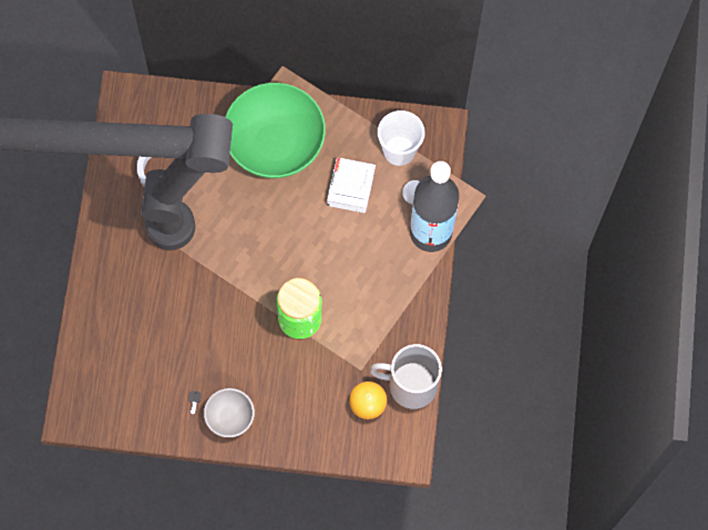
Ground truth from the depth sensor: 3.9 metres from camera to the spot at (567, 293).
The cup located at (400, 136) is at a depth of 3.2 metres.
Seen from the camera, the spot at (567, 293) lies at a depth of 3.9 metres.
